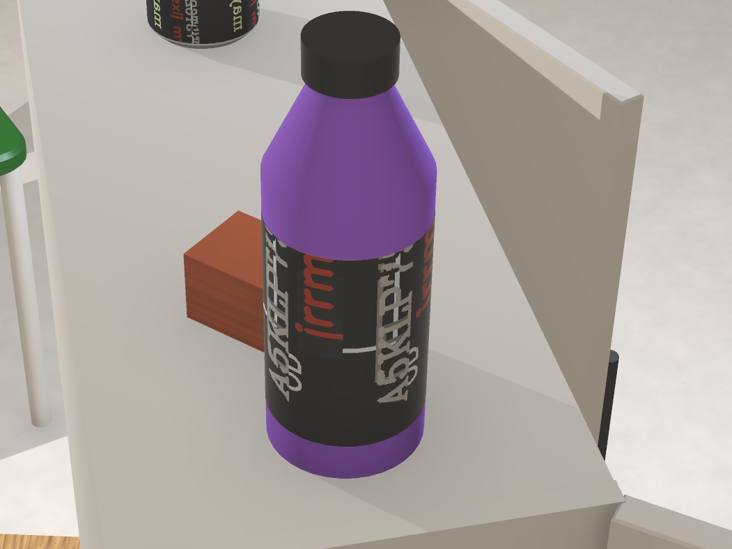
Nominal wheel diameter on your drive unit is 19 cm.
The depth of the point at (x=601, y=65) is 328 cm.
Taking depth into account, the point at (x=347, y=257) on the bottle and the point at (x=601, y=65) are 280 cm apart.
